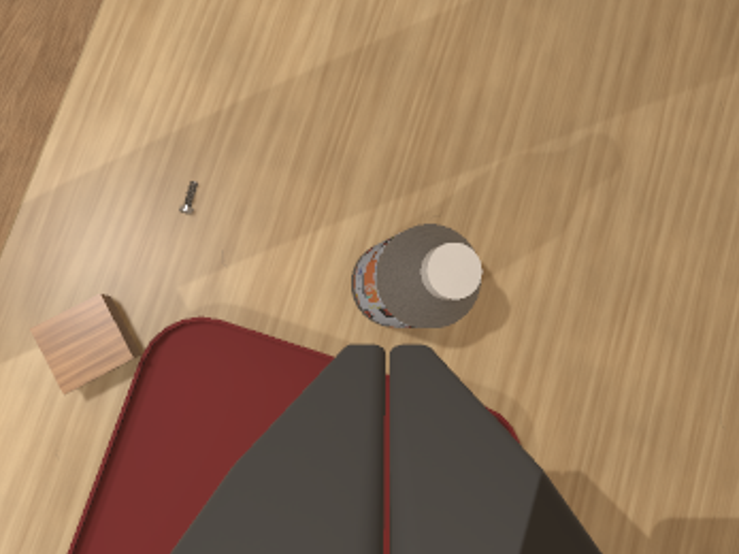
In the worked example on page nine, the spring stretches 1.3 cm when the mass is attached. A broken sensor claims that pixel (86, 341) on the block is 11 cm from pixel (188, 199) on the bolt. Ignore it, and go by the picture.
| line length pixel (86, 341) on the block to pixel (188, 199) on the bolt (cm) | 12 |
